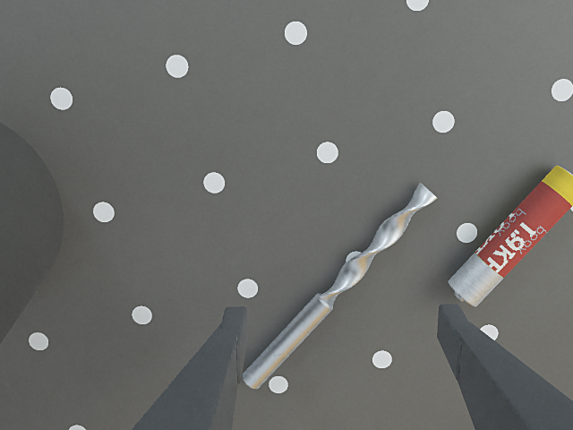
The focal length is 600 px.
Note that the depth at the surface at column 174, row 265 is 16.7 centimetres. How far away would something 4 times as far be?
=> 66.8 centimetres
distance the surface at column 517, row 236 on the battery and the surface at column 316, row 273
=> 5.4 centimetres
